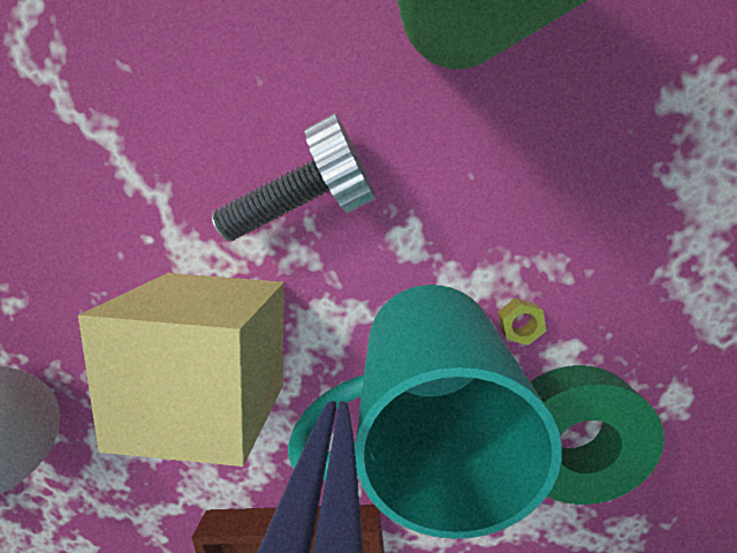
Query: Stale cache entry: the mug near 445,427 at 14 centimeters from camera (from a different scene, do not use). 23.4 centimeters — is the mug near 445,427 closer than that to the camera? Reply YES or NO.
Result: YES.
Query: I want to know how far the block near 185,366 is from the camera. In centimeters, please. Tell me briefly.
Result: The block near 185,366 sits 14.6 centimeters from the camera.
